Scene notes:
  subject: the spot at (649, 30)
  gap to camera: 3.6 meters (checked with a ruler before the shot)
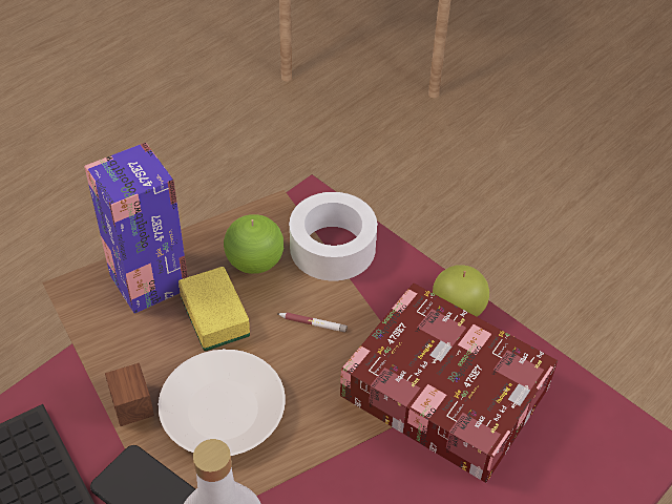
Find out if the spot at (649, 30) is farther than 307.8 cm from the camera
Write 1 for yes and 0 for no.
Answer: 1
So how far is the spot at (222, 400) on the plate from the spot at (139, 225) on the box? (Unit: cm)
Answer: 29.1 cm.
